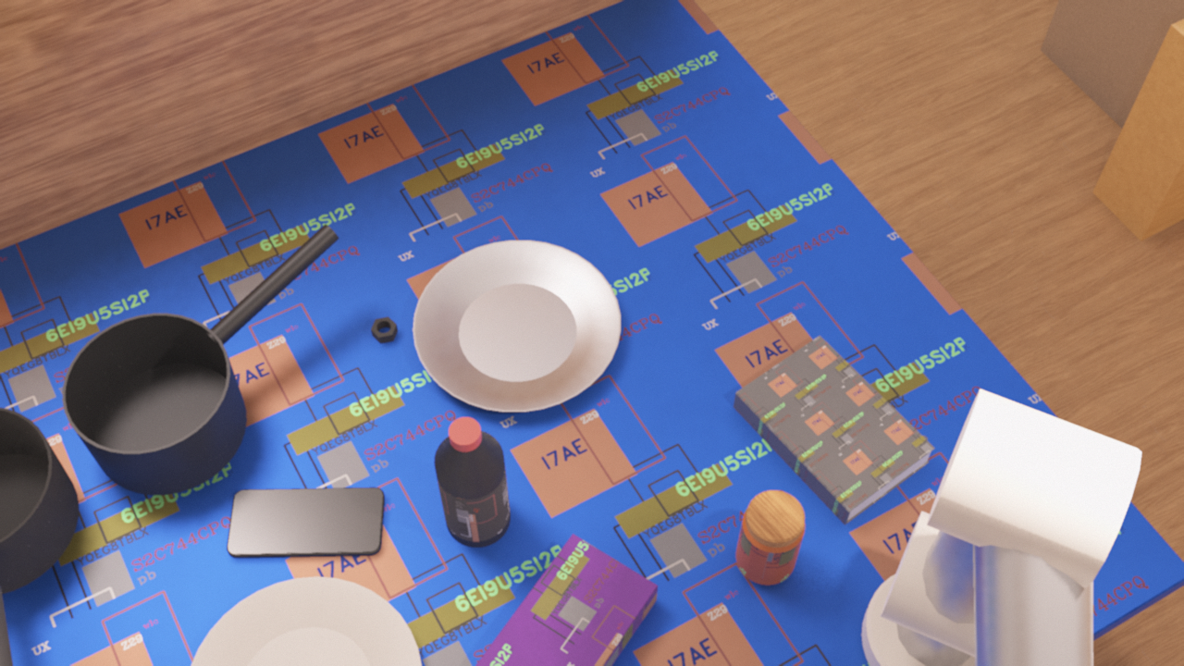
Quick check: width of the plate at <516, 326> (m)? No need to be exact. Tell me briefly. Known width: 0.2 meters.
0.2 meters wide.
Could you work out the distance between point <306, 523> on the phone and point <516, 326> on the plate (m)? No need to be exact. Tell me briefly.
Straight line: 0.3 meters.
